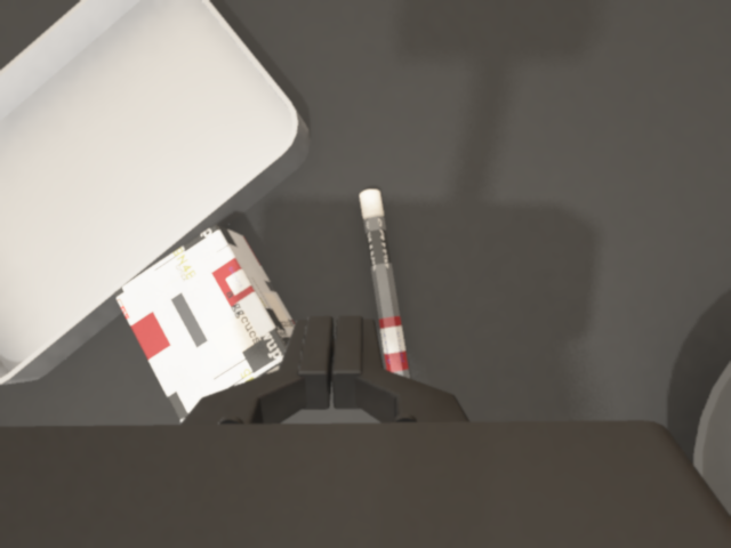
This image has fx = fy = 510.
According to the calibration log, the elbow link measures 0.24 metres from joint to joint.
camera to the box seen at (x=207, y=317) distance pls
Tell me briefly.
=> Somewhere near 0.244 metres.
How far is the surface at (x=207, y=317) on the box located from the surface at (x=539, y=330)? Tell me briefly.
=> Estimated: 0.163 metres.
